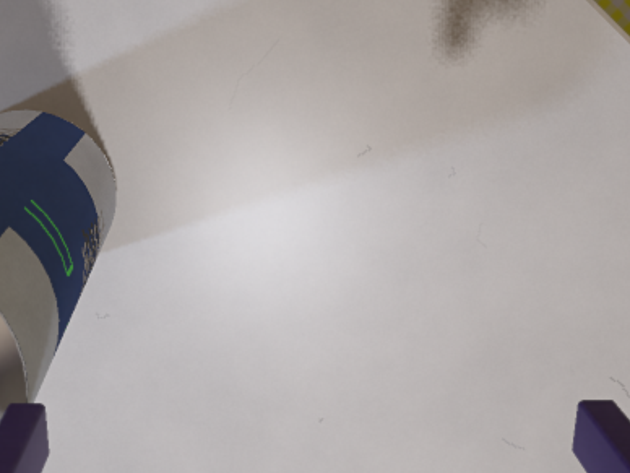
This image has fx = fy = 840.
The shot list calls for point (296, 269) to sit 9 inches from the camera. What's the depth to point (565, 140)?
10.9 inches.
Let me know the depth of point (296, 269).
11.1 inches.
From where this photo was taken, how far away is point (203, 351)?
11.3 inches.
